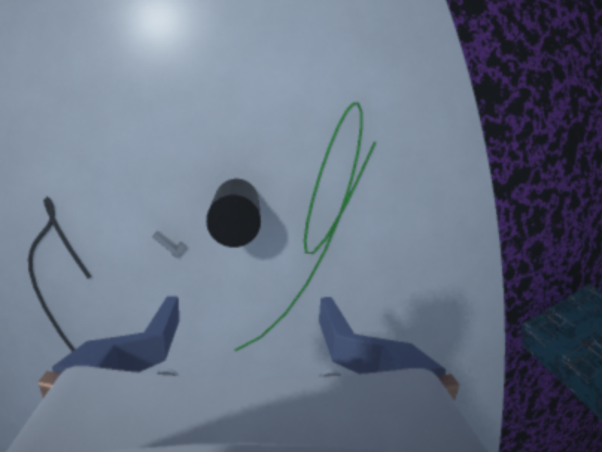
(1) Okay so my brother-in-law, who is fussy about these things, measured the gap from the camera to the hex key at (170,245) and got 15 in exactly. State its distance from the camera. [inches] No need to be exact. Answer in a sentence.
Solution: The depth is 15 in.
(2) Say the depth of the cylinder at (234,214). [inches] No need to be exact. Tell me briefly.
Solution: 12 in from the camera.
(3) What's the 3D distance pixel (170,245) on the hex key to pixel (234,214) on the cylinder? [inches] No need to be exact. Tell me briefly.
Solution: 4 in
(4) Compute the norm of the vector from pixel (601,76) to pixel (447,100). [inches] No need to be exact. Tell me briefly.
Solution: Straight line: 62 in.
